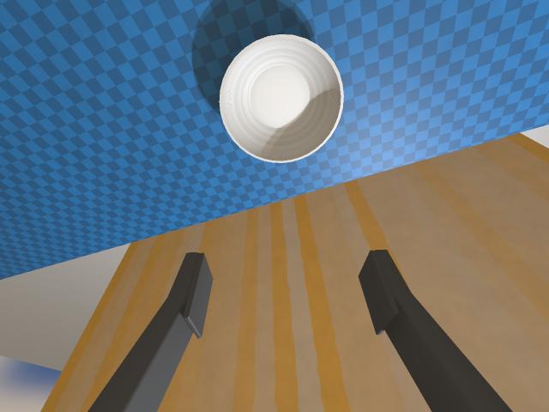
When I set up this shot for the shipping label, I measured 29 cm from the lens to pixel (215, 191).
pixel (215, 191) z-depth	29 cm.
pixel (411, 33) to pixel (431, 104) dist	7 cm.
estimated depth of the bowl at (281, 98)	21.5 cm.
